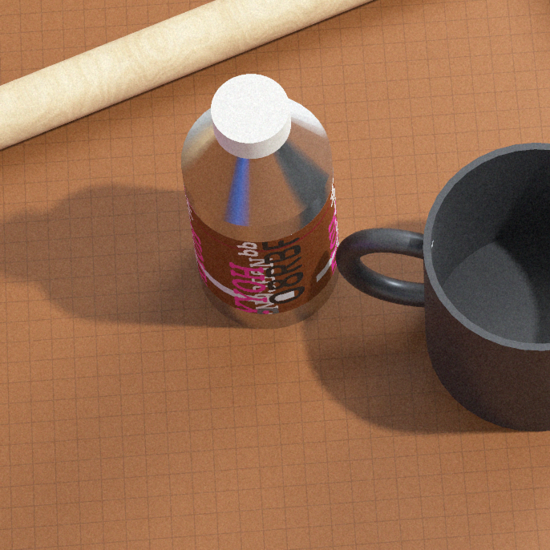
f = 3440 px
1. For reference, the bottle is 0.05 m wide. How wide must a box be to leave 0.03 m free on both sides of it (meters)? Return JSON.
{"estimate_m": 0.11}
